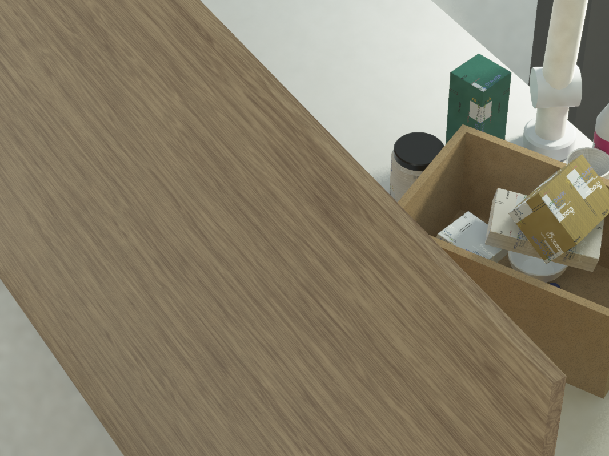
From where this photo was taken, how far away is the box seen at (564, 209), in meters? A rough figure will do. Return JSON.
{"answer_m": 2.4}

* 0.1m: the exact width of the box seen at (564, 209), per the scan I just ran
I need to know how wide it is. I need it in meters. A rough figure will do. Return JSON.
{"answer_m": 0.1}

